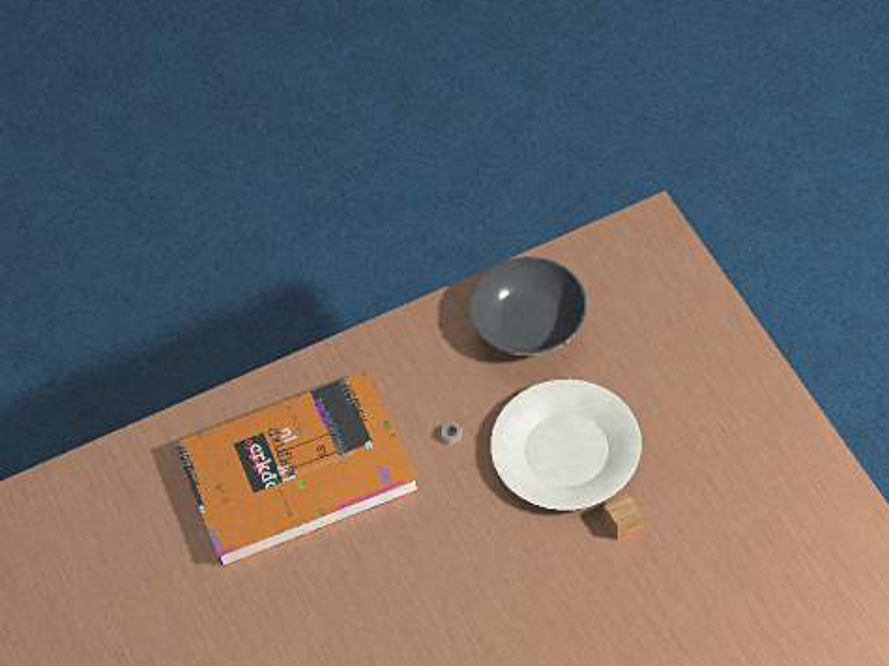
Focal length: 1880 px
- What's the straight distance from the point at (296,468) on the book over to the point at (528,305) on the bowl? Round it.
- 0.3 meters.
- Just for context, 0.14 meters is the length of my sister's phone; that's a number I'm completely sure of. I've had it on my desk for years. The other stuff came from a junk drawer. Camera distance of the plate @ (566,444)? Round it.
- 2 meters.
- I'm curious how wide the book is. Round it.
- 0.2 meters.
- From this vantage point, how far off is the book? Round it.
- 1.9 meters.
